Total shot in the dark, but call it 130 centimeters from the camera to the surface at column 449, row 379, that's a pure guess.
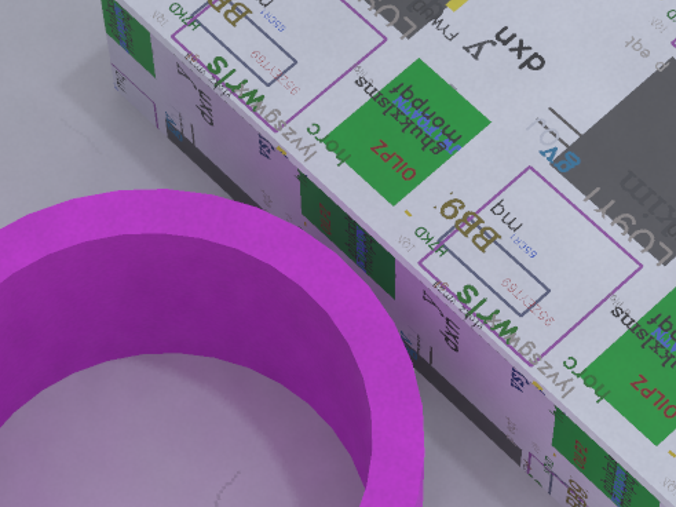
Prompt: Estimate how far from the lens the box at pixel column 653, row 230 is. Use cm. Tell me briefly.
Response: Approximately 52.6 centimeters.

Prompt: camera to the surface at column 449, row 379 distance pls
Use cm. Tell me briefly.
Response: About 54.5 centimeters from the camera.

